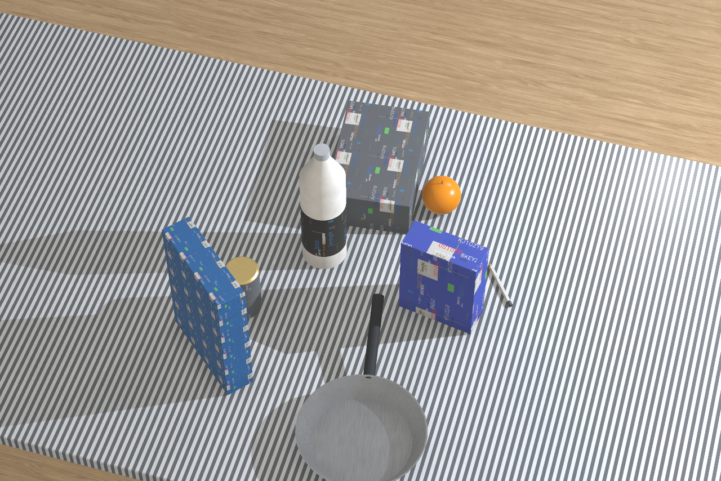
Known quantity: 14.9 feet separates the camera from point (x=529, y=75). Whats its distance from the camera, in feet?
From what you told me, 14.9 feet.

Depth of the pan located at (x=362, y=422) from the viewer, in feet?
The depth is 10.4 feet.

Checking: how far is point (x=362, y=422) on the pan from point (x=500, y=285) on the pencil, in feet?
Straight line: 1.3 feet.

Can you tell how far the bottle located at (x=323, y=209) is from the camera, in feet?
The camera is 10.7 feet from the bottle located at (x=323, y=209).

